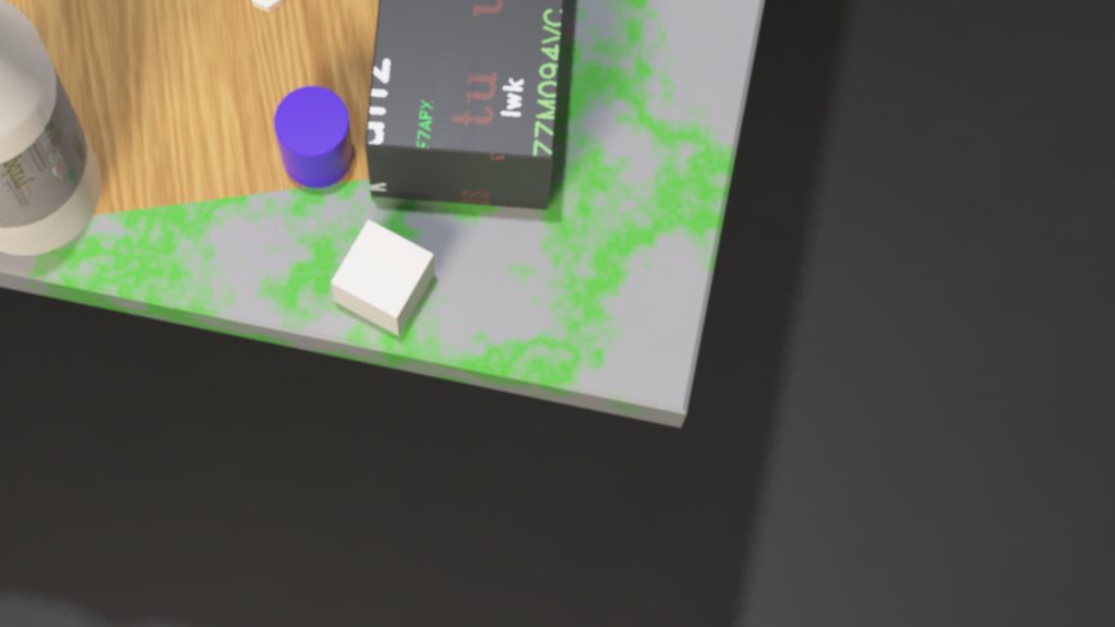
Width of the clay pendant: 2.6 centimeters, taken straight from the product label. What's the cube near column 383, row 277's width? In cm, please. 3.3 centimeters wide.
